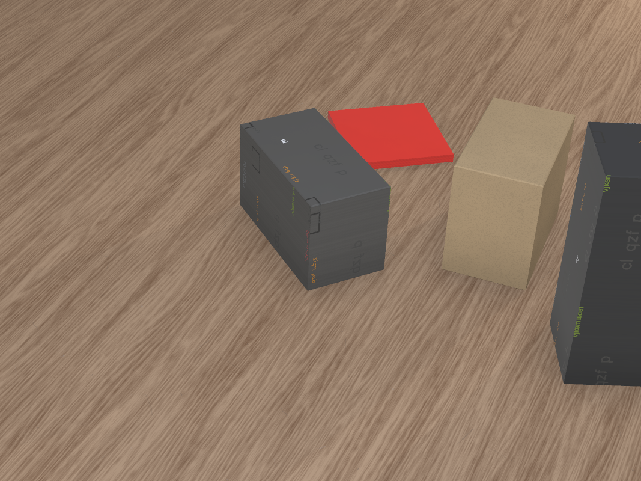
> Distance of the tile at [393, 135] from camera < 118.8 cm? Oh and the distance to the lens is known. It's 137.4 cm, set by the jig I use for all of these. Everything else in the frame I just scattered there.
nope
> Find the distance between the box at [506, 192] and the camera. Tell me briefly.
The depth is 112.7 cm.
